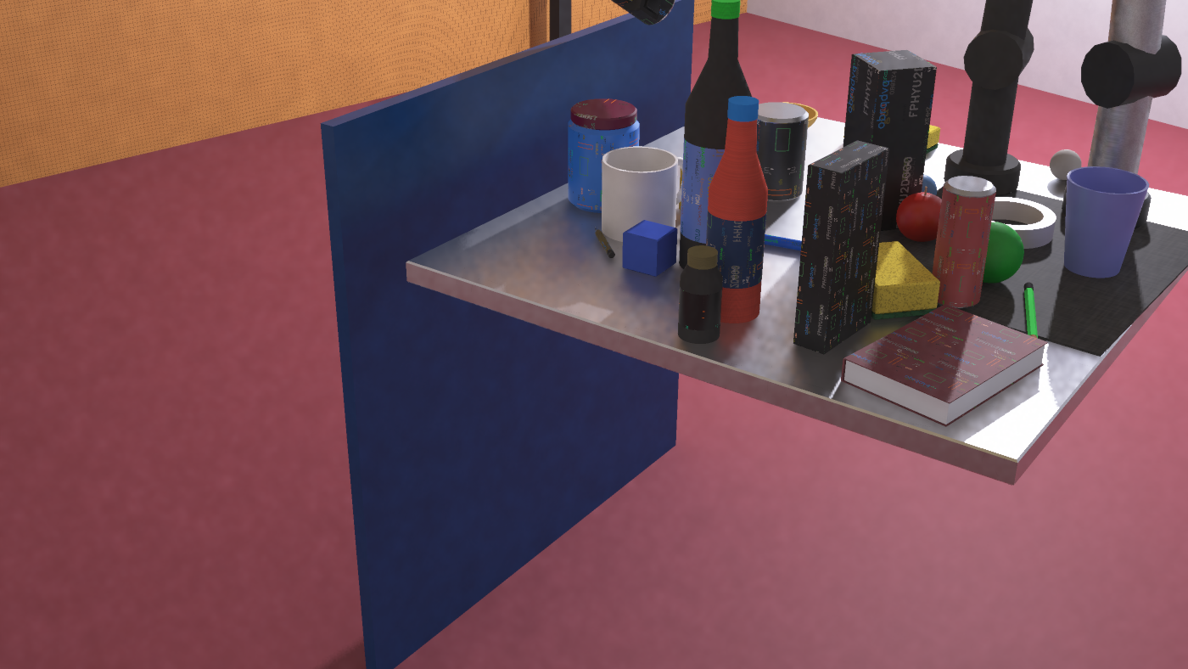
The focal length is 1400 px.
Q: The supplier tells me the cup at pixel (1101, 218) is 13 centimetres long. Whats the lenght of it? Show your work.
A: Actual size ~ 13.0 cm (from the question)
There's nothing to calculate: the length is 13.0 cm.
